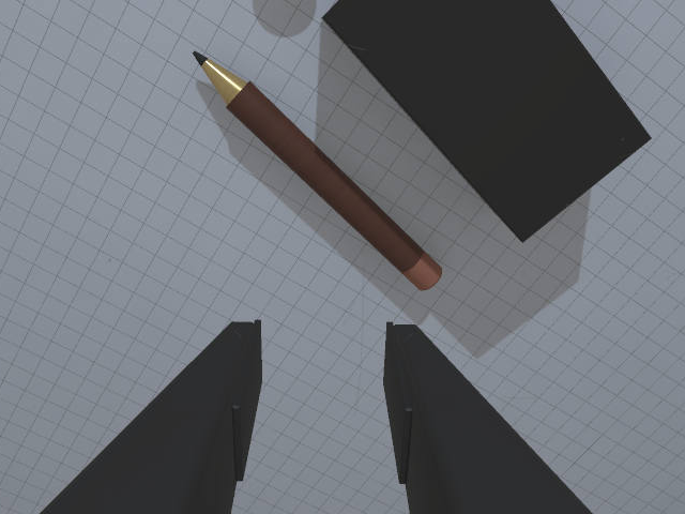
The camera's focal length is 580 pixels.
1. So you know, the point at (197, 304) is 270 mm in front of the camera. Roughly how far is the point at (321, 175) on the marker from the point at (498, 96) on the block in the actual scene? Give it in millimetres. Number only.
74
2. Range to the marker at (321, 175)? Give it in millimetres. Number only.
235
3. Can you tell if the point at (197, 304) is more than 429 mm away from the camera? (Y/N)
N
